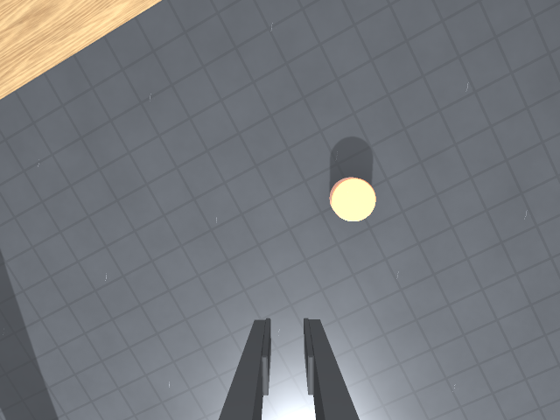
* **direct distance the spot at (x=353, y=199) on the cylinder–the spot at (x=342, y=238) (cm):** 6
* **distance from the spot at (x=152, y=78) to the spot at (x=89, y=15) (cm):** 95
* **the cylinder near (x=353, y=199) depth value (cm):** 39
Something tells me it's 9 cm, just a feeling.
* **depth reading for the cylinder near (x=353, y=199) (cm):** 39
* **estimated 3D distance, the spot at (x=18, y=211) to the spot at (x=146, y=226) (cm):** 17
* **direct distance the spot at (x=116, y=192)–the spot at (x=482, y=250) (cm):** 45
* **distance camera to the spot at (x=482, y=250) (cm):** 41
